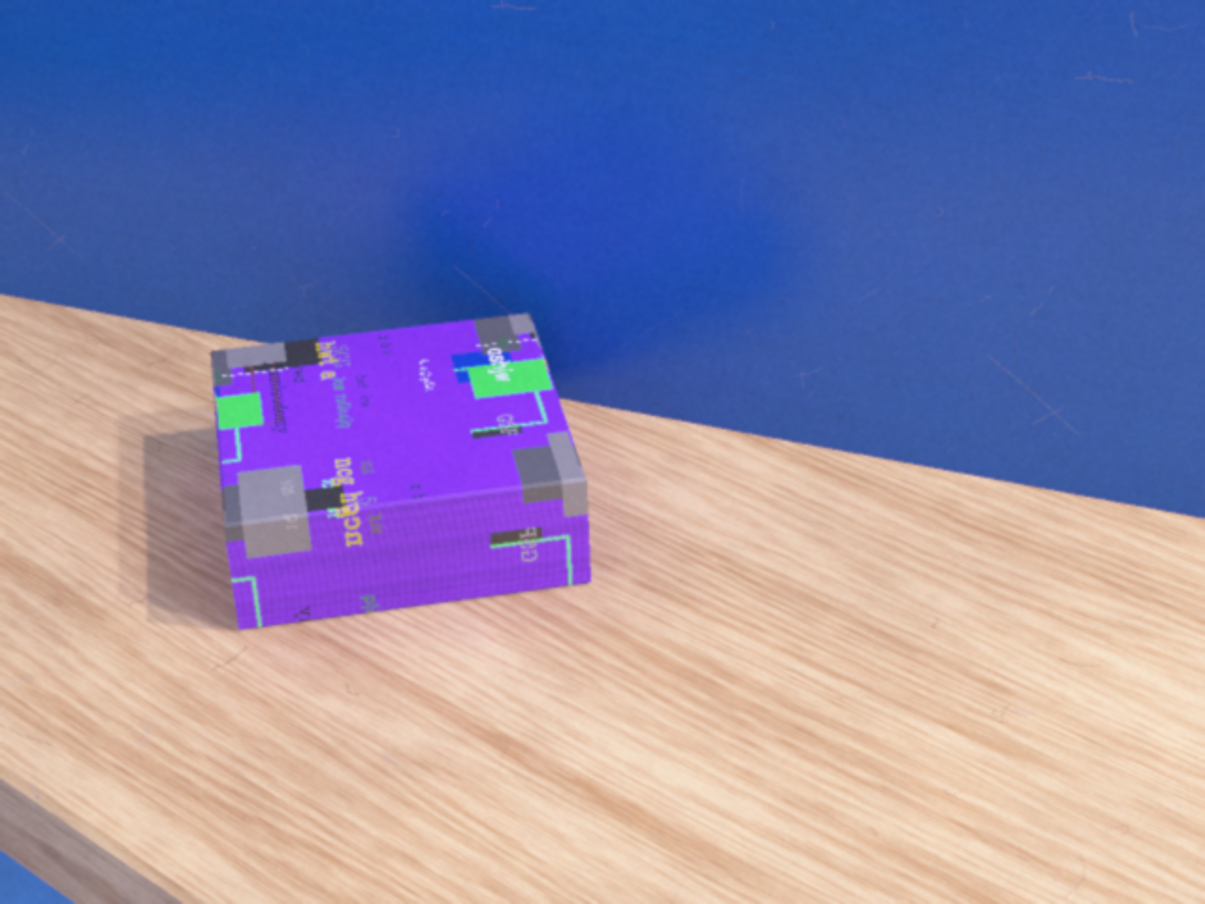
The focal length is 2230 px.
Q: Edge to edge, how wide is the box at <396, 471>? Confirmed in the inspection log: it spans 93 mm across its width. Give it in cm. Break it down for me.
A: True span = 9.3 cm, as given
So the width is 9.3 cm.
